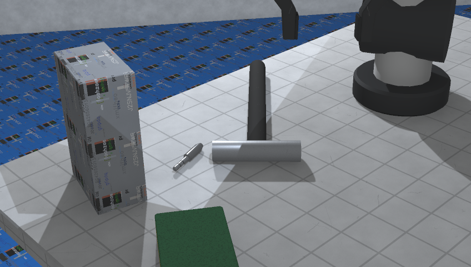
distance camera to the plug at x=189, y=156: 84.2 cm
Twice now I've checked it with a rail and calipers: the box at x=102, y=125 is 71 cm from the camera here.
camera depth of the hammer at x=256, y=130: 86.8 cm
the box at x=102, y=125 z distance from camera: 71 cm
